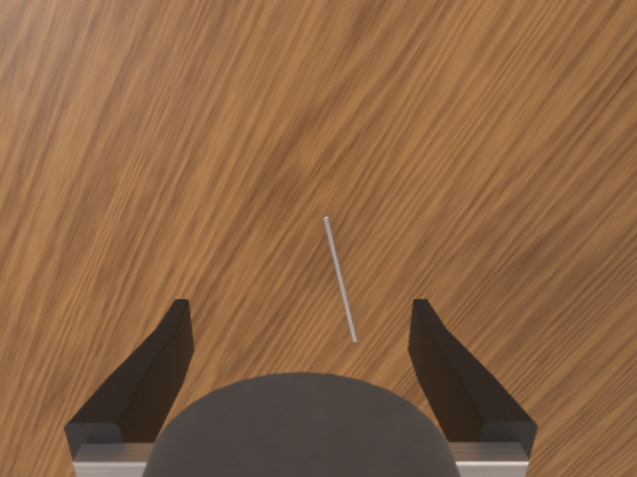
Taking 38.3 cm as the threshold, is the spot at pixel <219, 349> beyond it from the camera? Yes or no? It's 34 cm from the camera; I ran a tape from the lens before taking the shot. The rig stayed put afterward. no
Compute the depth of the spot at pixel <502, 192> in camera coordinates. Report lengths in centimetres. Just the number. 29.5
